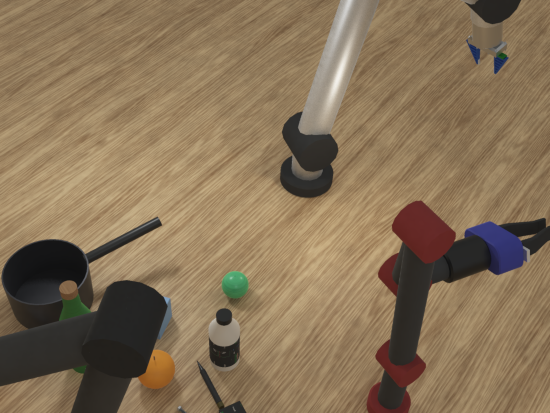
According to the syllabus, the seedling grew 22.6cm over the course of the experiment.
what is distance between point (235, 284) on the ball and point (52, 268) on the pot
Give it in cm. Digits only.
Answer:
40.5
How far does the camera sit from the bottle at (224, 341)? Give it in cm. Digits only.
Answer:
141.4
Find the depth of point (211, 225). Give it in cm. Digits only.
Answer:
175.5
